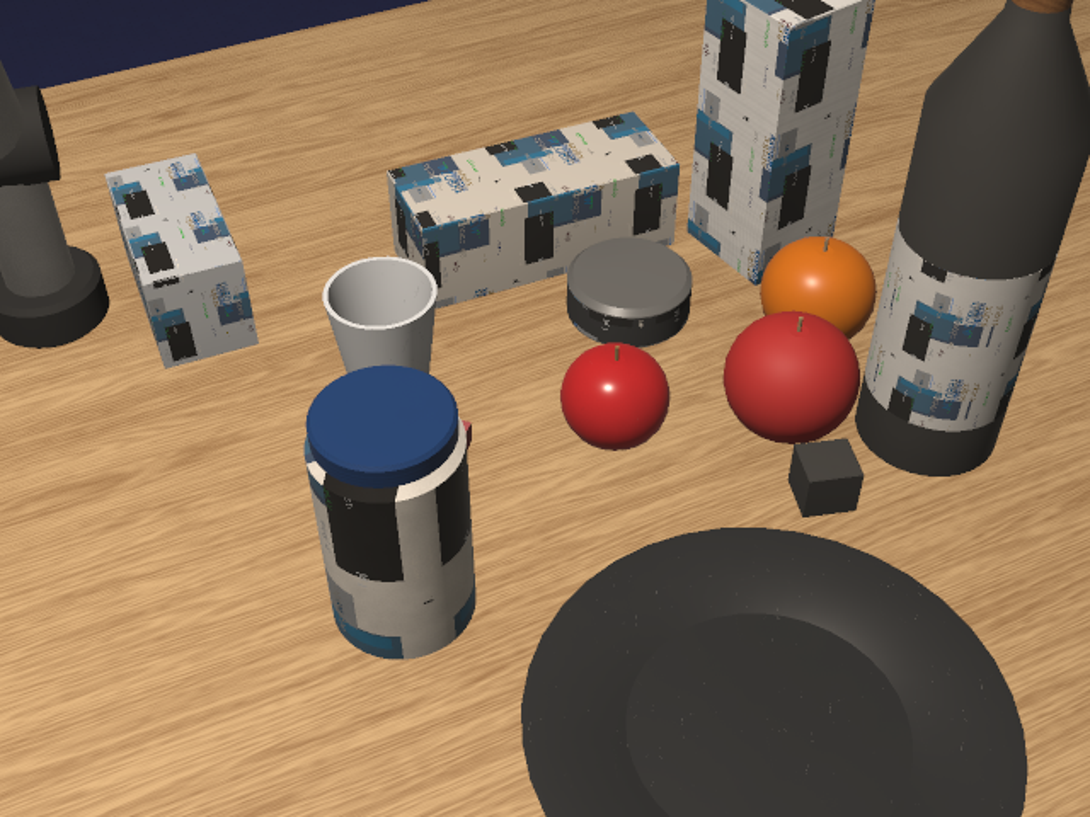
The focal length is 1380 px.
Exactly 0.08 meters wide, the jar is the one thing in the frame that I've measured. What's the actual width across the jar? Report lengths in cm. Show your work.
Real size ≈ 8.0 cm (from the question)
There's nothing to calculate: the width is 8.0 cm.
